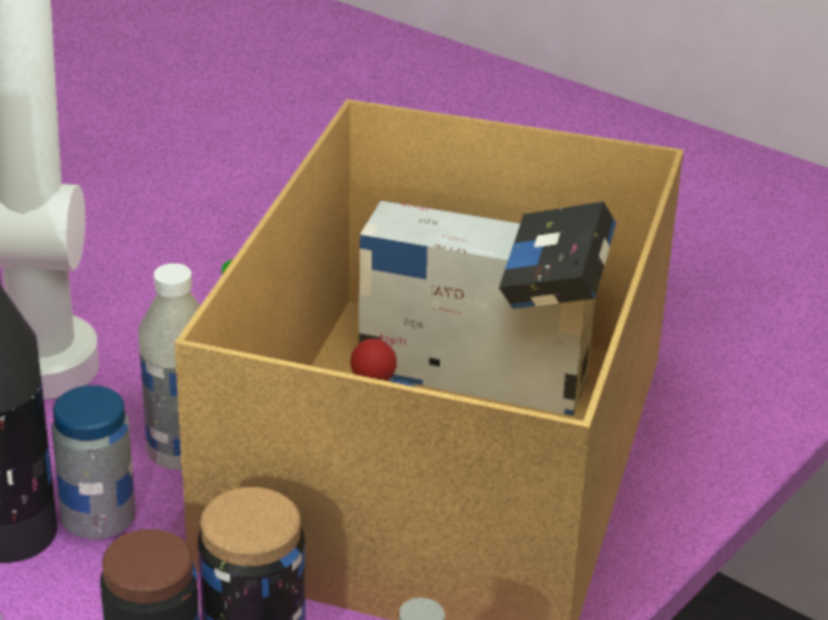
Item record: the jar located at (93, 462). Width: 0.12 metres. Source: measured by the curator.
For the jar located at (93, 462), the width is 0.12 metres.
